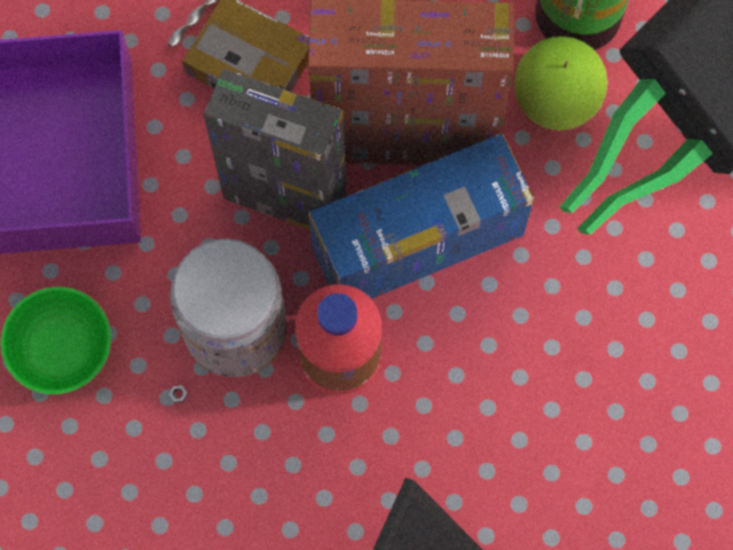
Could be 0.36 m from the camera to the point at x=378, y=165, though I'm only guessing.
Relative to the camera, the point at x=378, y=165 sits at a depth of 1.53 m.
